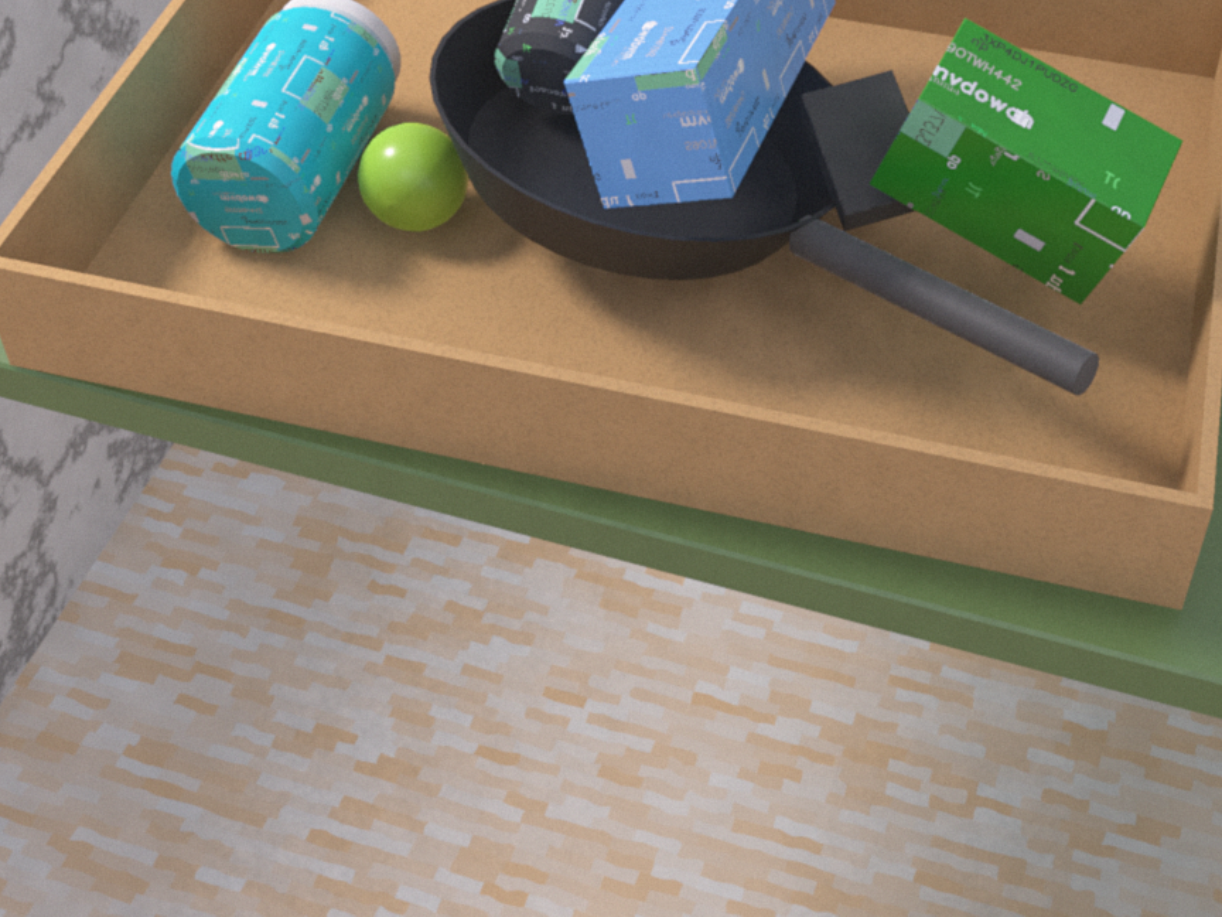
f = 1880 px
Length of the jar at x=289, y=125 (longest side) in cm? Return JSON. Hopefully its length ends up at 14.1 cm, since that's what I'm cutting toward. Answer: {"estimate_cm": 15.5}
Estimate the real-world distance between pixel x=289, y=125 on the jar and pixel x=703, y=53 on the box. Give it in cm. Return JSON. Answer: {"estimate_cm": 24.3}
